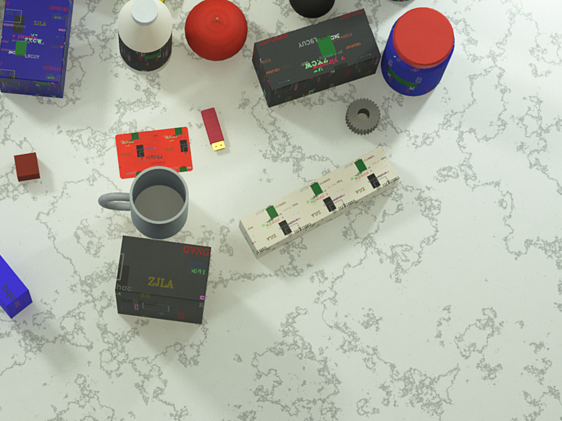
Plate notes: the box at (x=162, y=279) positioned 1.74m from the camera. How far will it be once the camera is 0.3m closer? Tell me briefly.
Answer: It works out to 1.44m.
